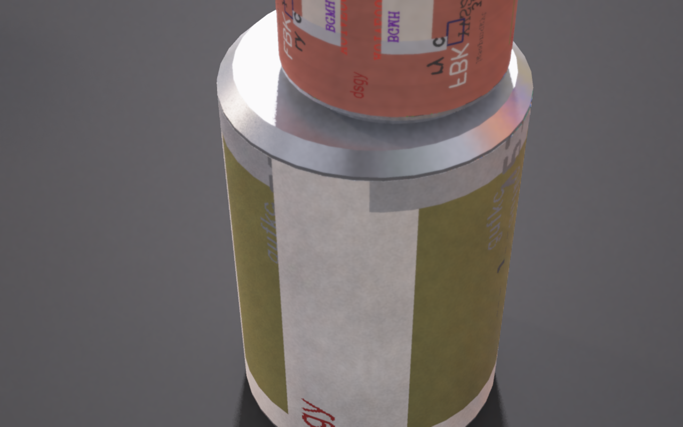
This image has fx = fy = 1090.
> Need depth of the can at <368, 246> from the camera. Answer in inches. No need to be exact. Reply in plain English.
In camera coordinates, the can at <368, 246> has a depth of 10 inches.
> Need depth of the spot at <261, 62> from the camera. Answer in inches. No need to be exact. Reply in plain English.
The distance between the lens and the spot at <261, 62> is 10 inches.
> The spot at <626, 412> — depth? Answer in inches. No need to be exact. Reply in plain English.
The camera sees the spot at <626, 412> at a depth of 12 inches.
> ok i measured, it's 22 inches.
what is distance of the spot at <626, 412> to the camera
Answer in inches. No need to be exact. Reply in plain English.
The camera is separated from the spot at <626, 412> by 22 inches.
